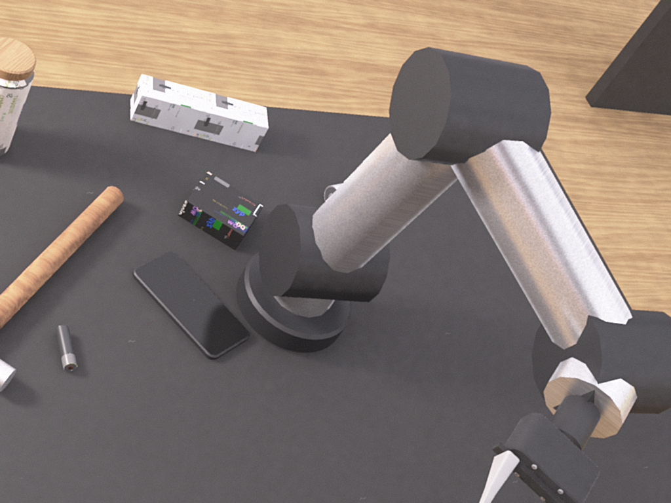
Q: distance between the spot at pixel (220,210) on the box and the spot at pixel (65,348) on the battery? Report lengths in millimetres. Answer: around 297 millimeters
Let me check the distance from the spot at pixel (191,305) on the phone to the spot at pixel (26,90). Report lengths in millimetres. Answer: around 306 millimeters
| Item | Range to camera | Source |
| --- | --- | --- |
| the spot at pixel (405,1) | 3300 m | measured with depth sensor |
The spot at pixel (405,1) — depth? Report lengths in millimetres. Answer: It looks closer to 3335 millimeters, so I'd double-check that 3300 m.
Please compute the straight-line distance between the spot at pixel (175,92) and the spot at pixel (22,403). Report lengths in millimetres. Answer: around 509 millimeters
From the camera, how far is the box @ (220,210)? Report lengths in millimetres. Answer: around 1494 millimeters
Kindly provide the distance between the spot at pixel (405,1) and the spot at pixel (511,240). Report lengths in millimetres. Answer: around 2265 millimeters
